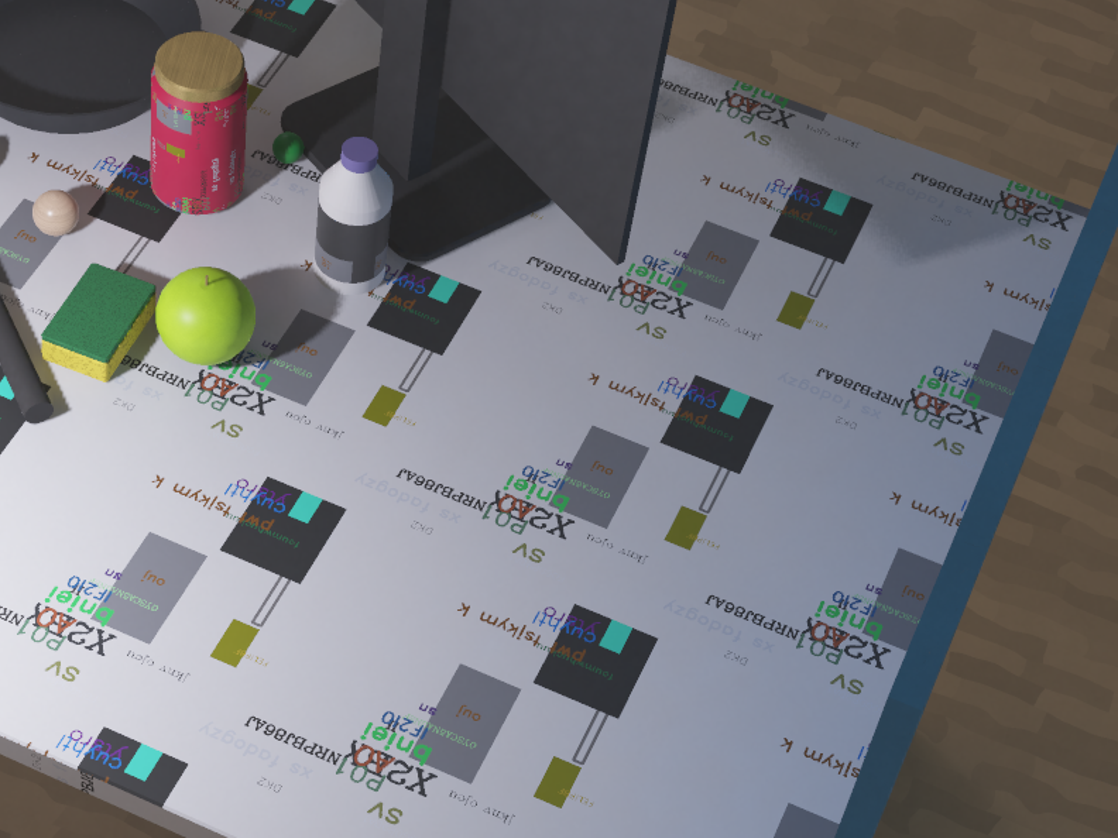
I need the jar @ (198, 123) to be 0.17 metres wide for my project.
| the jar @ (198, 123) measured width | 0.08 metres. |
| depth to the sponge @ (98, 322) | 2.2 metres. |
